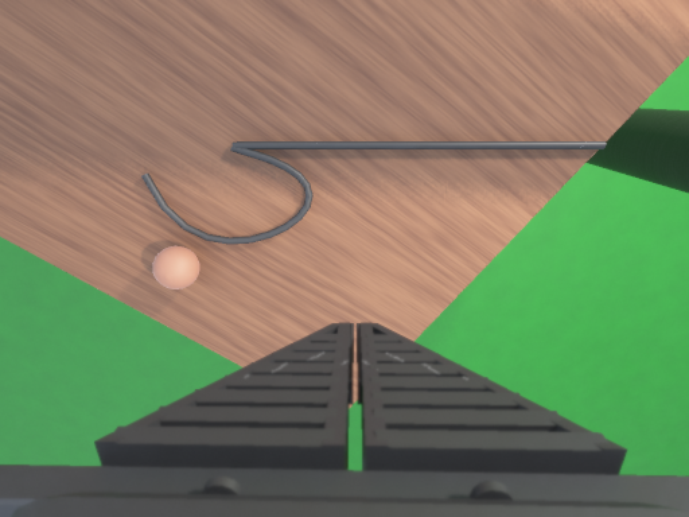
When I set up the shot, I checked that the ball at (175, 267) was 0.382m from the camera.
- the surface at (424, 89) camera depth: 0.35m
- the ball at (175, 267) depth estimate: 0.382m
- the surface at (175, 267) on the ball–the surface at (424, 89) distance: 0.3m
